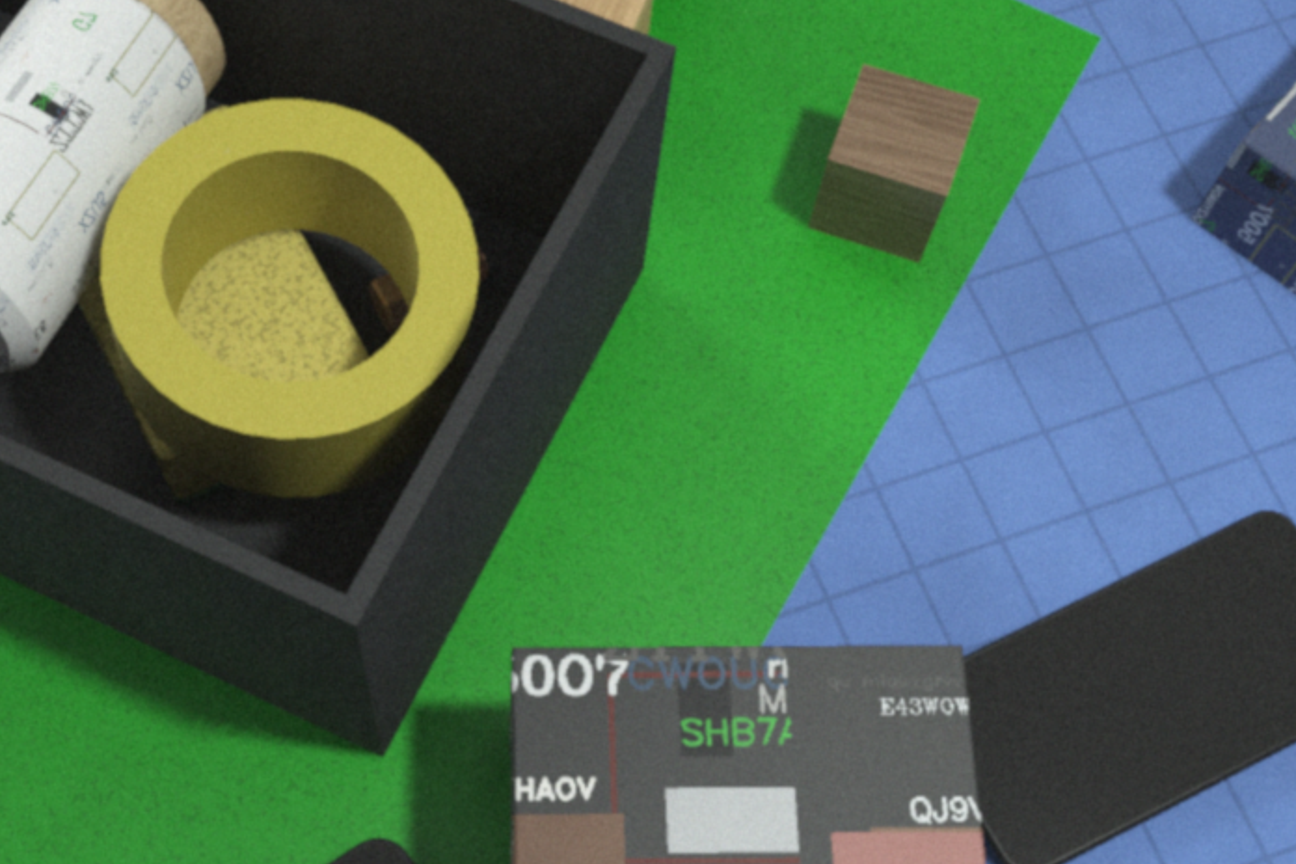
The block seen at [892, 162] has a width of 40 millimeters.
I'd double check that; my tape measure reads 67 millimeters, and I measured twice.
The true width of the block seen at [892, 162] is 67 millimeters.
